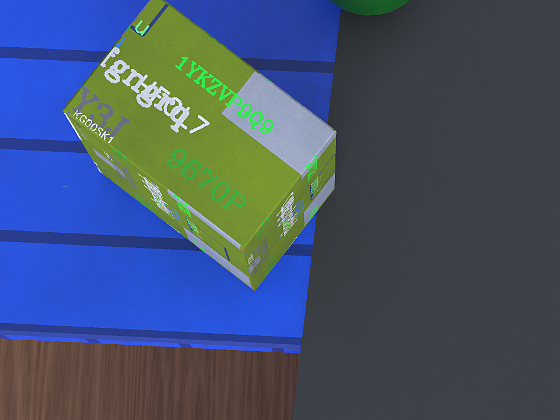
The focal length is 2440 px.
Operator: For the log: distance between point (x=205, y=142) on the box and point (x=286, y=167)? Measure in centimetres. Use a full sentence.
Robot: As the crow flies, point (x=205, y=142) on the box to point (x=286, y=167) is 3.5 centimeters.
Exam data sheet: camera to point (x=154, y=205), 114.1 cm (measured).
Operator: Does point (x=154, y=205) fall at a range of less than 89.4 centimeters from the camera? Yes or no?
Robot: no
